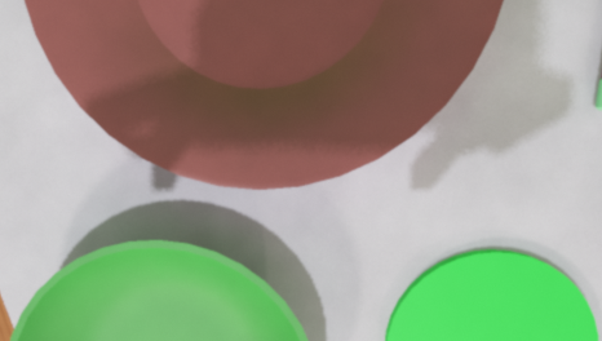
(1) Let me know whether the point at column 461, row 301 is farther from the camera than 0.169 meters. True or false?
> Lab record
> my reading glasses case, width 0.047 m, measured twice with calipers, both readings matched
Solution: True
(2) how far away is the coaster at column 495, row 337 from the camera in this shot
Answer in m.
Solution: 0.202
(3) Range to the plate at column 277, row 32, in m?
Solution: 0.176
